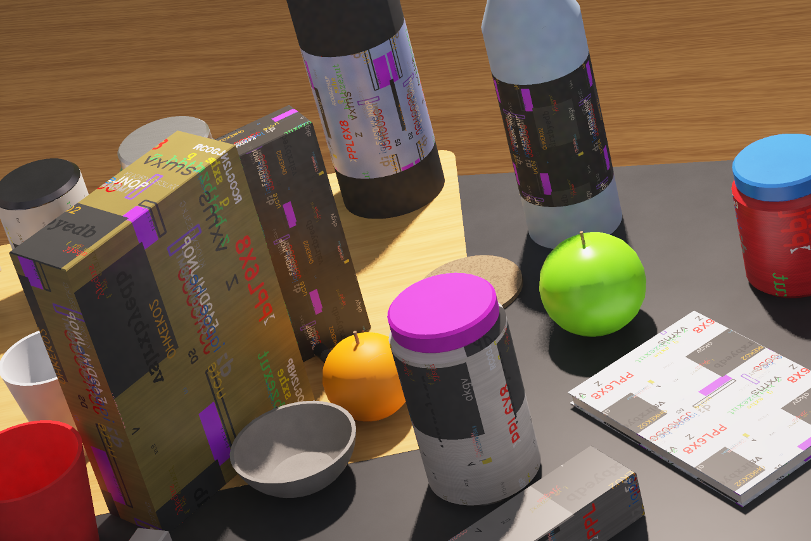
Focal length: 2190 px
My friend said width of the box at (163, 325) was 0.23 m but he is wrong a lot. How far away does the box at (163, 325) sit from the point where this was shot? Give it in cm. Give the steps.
Actual size ~ 17.3 cm
Edge pixels: (57, 376), (280, 290)
Apparent size = sqrt((280 - 57)**2 + (376 - 290)**2) = 239 px
Depth = focal length * actual size / apparent size = 2190 * 17.3 / 239 = 158.5 cm
